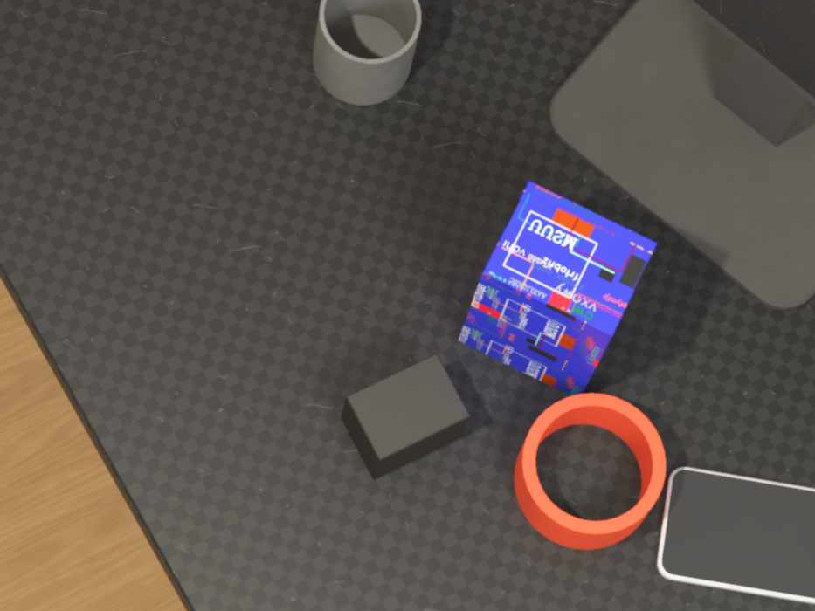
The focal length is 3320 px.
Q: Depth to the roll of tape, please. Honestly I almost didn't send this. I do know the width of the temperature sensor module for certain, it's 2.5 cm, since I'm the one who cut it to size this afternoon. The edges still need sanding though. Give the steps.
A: Actual size ≈ 9.1 cm
Edges: (529, 431), (648, 510)
Apparent size = √((648 - 529)² + (510 - 431)²) = 143 px
Depth = focal length · actual size / apparent size = 3320 · 9.1 / 143 = 211.3 cm
